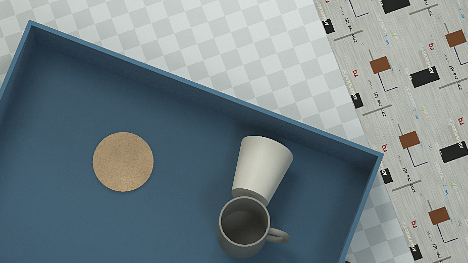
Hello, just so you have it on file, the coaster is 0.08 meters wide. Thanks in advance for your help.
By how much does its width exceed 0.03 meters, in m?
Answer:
0.05 meters
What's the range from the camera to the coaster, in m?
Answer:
2.79 meters
